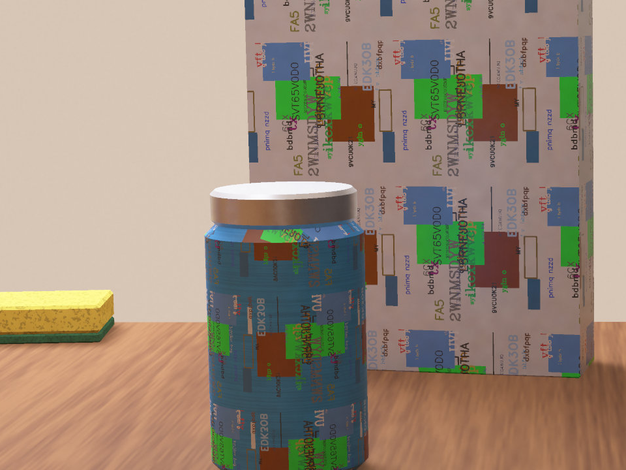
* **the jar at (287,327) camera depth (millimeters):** 754
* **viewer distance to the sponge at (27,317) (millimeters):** 1130
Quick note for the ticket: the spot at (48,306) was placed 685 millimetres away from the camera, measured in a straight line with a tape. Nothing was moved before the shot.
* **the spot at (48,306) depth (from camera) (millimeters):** 685
